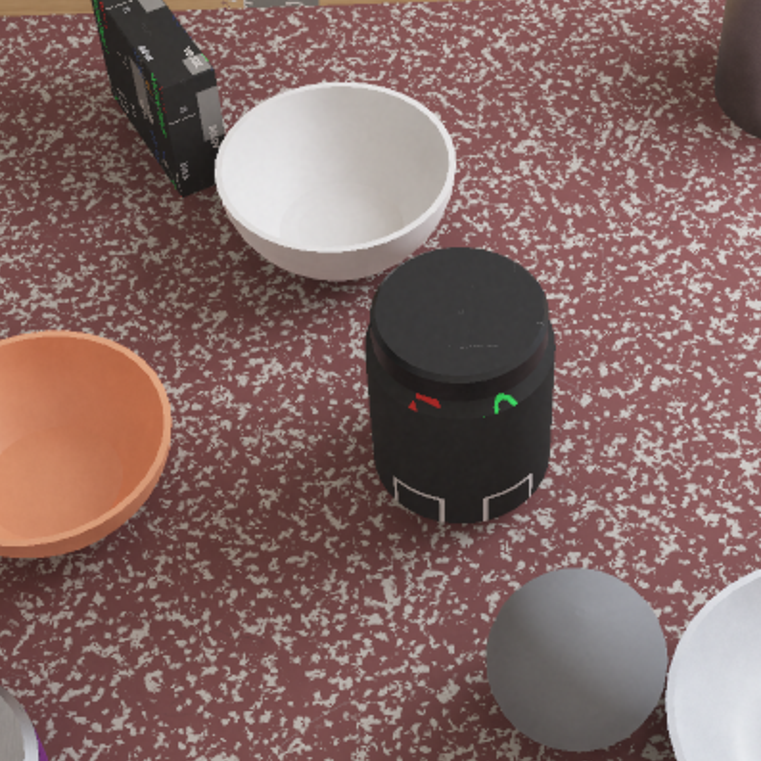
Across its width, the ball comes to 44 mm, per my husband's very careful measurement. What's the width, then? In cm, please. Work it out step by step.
Physical size = 4.4 cm (as stated)
Answer: 4.4 cm
